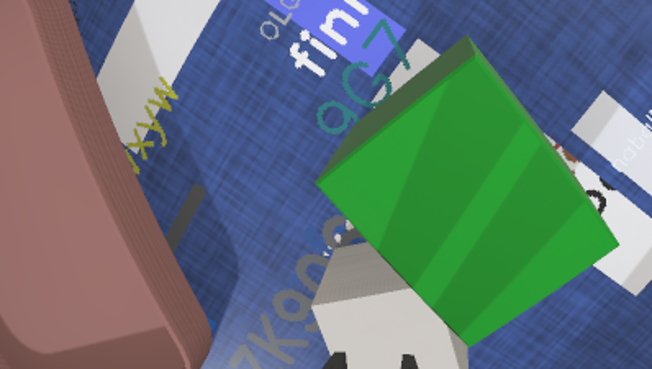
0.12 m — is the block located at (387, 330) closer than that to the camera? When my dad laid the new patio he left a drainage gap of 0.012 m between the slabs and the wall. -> no
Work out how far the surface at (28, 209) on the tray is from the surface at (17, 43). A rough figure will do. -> approx. 0.07 m
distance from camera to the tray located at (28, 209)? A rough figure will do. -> approx. 0.23 m
